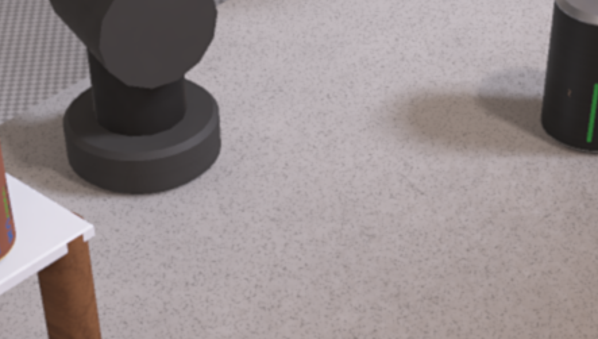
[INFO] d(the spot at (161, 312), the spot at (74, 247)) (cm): 15.6
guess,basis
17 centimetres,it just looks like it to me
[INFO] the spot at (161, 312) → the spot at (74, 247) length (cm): 15.6
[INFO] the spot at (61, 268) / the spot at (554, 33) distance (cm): 41.1
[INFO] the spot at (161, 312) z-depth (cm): 83.1
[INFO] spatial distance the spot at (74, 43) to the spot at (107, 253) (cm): 172.7
